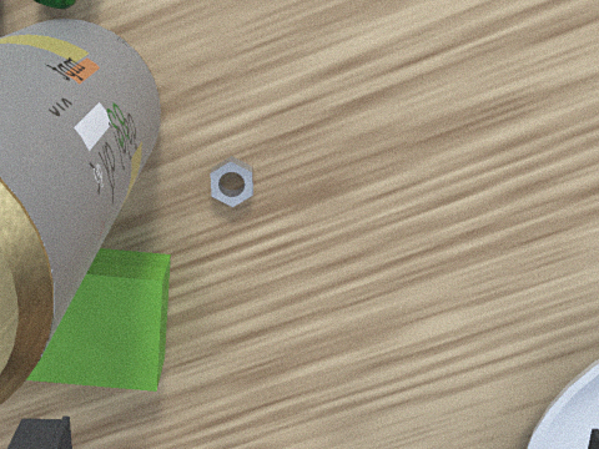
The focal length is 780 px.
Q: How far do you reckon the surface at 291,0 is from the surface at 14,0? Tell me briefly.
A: roughly 8.1 centimetres
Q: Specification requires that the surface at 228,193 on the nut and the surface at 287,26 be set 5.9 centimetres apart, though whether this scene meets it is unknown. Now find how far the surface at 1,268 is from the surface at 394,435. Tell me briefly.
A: It's about 20.2 centimetres.
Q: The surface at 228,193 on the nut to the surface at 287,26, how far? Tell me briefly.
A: About 5.4 centimetres.
